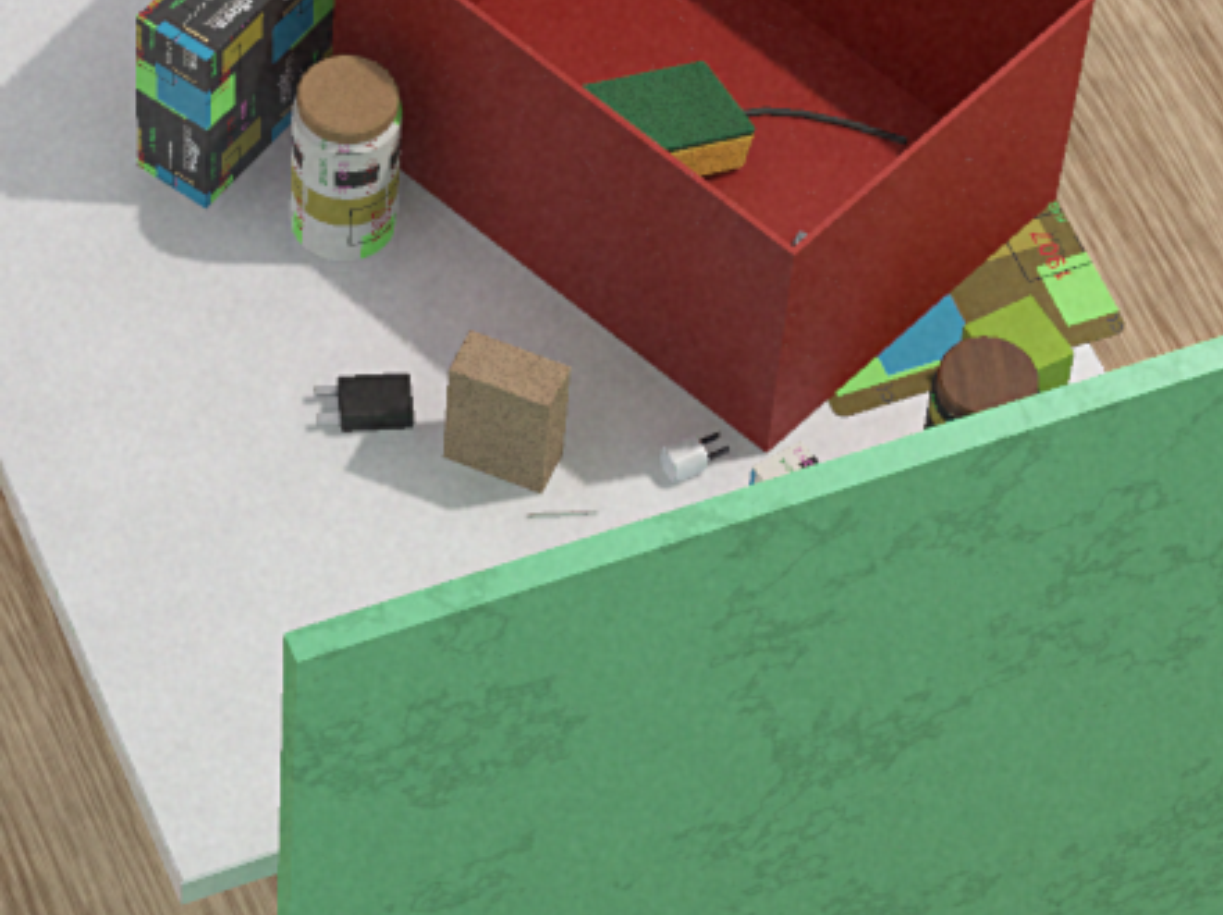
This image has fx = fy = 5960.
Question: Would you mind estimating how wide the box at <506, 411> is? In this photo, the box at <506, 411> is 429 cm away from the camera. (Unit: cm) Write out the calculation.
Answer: Depth = 429.0 cm (given)
Edges: (447, 390), (565, 433)
Size in the image = sqrt((565 - 447)^2 + (433 - 390)^2) = 126 px
Actual size = depth * size in the image / focal length = 429.0 * 126 / 5960 = 9.1 cm
